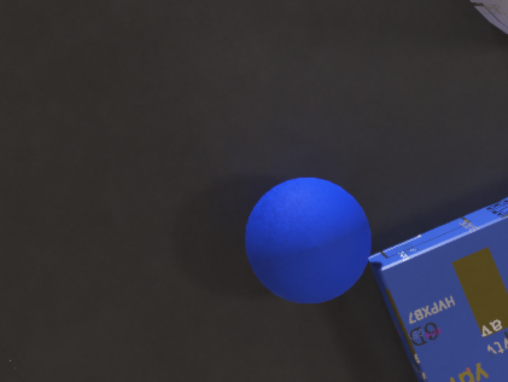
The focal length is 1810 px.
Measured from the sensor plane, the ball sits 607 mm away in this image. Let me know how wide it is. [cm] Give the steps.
Distance from the camera ~ 60.7 cm (from the question)
Edge pixels: (245, 240), (371, 240)
Size in pixels = 371 - 245 = 126 px
Actual size = distance from the camera * size in pixels / focal length = 60.7 * 126 / 1810 = 4.2 cm
